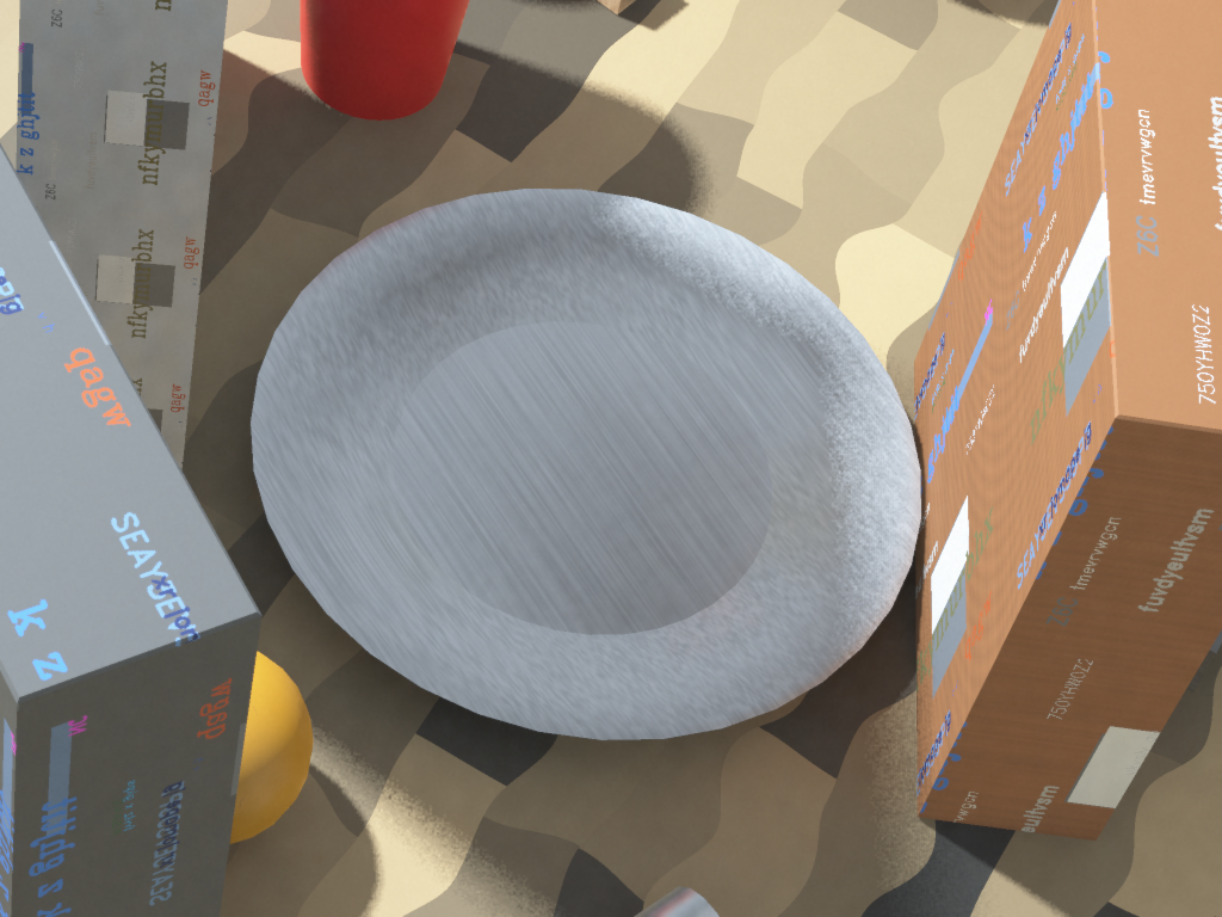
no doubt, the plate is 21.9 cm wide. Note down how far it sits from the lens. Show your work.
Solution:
Physical span ≈ 21.9 cm (from the question)
Edge pixels: (260, 369), (911, 558)
Apparent span = √((911 − 260)² + (558 − 369)²) = 678 px
Focal length ≈ 3130 px
Depth = focal length × physical span ÷ apparent span = 3130 × 21.9 ÷ 678 = 101.1 cm
